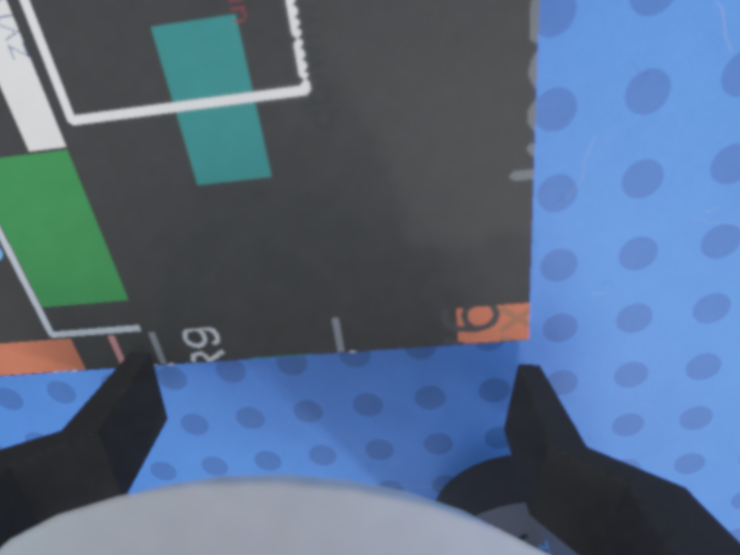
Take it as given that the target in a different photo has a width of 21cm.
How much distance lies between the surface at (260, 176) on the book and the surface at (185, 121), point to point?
Roughly 1.6cm
